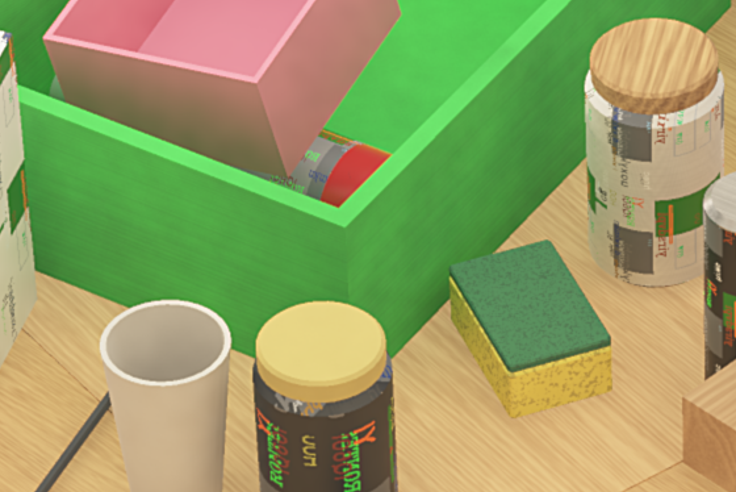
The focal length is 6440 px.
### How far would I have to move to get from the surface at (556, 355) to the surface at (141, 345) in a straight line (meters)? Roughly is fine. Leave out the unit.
0.2

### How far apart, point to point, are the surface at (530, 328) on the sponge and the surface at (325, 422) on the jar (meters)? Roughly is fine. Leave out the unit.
0.2

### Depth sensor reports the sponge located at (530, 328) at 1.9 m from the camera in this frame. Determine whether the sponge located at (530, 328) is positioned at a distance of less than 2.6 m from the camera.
yes

